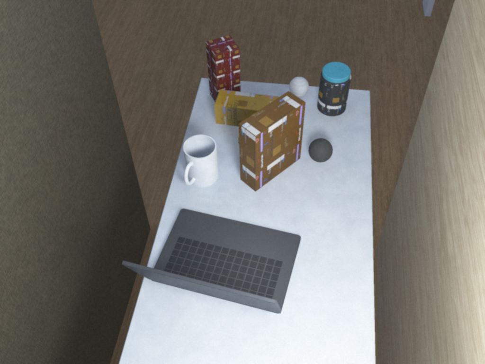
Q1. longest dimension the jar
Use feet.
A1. 0.5

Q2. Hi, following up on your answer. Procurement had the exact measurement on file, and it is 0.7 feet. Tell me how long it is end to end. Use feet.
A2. 0.7

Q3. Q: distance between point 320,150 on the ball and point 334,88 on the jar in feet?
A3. 0.9

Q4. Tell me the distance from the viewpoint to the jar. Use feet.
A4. 6.8

